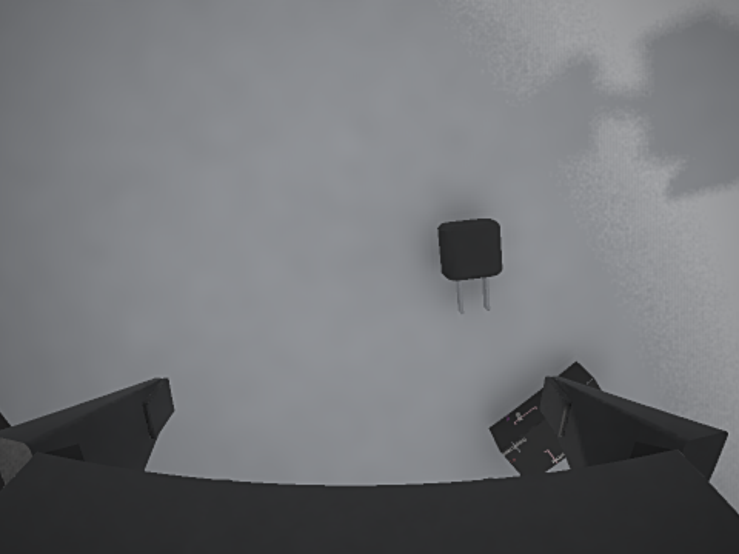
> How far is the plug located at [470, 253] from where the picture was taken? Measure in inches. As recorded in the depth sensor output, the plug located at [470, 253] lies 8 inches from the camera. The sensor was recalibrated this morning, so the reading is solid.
That's 8 inches.
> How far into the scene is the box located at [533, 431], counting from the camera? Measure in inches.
The depth is 8.8 inches.
